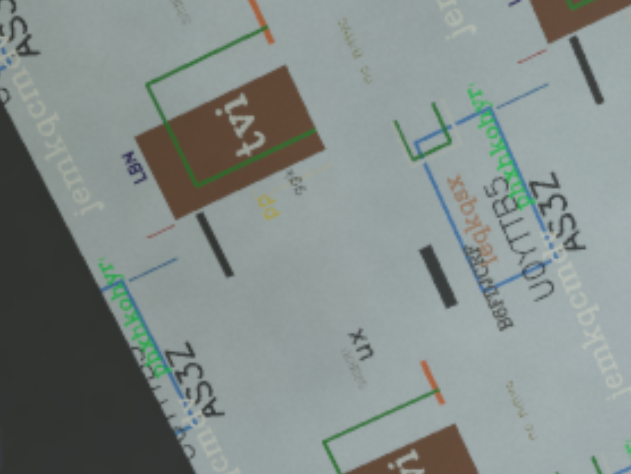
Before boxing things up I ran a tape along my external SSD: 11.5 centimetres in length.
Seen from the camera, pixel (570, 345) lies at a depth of 15.9 centimetres.
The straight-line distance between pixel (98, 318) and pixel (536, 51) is 9.7 centimetres.
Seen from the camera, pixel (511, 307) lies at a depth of 15.7 centimetres.
